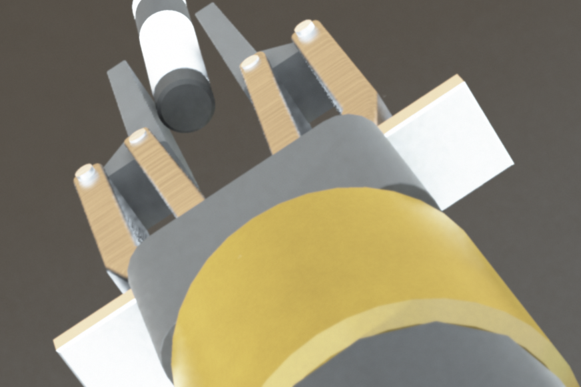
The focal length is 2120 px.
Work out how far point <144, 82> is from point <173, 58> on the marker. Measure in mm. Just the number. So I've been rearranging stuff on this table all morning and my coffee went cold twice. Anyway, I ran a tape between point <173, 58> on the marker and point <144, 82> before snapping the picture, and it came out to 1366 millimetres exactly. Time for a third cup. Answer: 1366
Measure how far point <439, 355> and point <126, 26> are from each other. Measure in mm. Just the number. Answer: 1604
